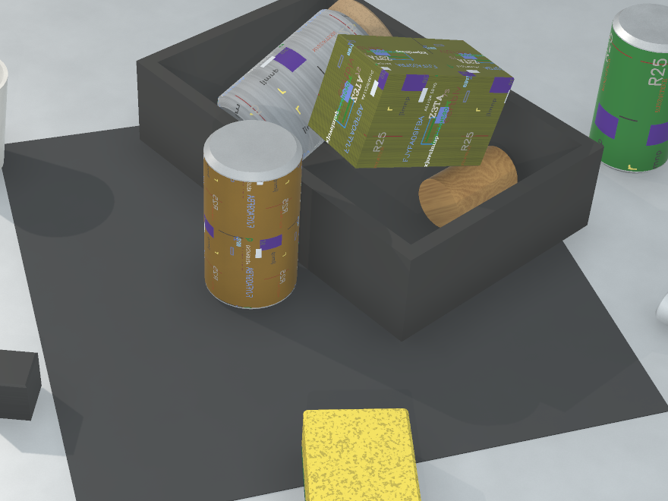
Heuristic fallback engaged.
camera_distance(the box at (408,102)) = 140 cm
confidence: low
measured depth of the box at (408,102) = 102 cm.
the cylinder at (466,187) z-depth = 109 cm.
